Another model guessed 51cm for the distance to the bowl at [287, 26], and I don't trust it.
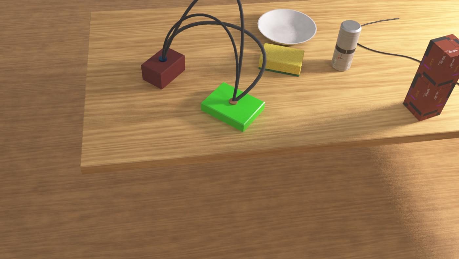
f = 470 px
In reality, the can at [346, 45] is 5.2cm wide.
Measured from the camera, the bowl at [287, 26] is 141.8cm away.
